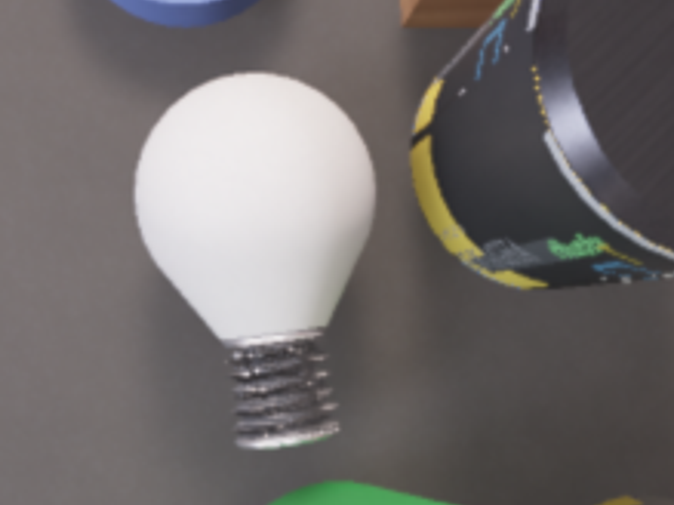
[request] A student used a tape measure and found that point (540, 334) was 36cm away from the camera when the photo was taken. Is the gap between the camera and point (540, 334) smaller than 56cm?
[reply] Yes
